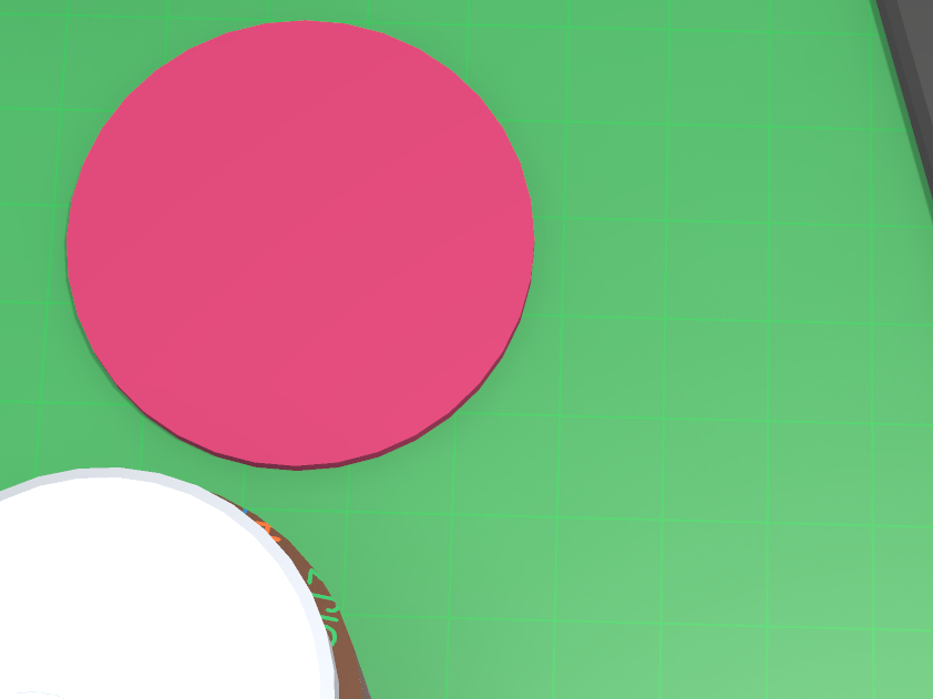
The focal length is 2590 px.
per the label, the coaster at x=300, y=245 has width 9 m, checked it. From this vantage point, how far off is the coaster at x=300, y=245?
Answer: 50 centimeters
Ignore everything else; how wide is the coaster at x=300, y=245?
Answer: That 9 m doesn't fit this picture. I'd estimate 9 centimeters.
